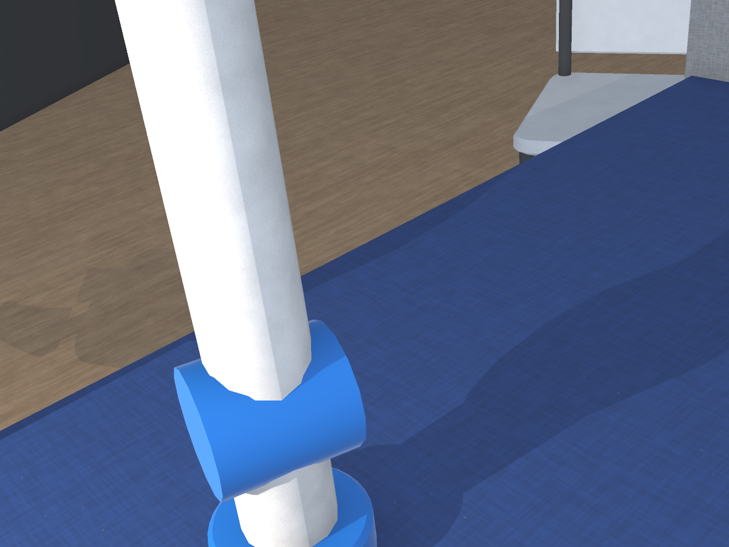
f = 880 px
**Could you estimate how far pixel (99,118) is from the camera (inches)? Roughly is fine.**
138 in

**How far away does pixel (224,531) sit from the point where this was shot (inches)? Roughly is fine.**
24 in

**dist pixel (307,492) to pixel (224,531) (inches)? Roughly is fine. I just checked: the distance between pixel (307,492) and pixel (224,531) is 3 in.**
3 in

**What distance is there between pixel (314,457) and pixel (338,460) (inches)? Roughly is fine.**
6 in

